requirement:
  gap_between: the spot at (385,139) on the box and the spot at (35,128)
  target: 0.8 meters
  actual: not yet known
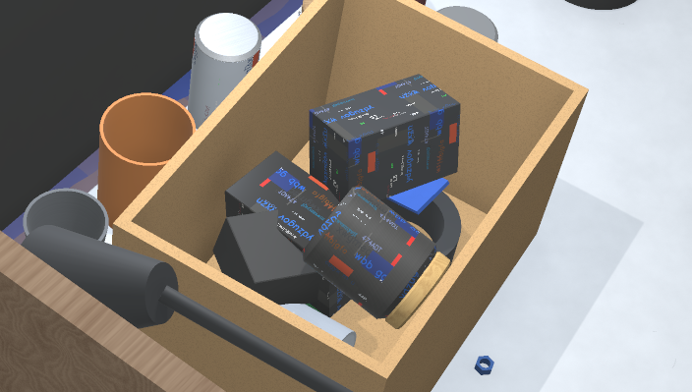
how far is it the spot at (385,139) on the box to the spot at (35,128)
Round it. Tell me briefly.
Straight line: 0.9 meters.

